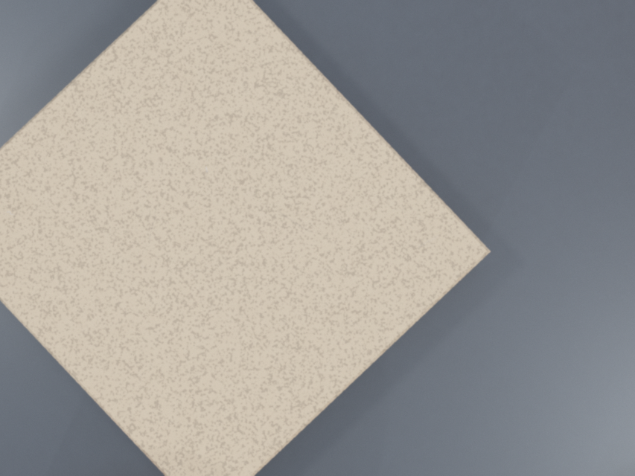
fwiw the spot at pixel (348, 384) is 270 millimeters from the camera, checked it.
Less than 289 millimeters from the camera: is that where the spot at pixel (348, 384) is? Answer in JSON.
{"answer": true}
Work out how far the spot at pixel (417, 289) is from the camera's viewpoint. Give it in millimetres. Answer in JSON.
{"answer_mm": 270}
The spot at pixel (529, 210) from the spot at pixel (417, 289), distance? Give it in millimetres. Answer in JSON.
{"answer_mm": 49}
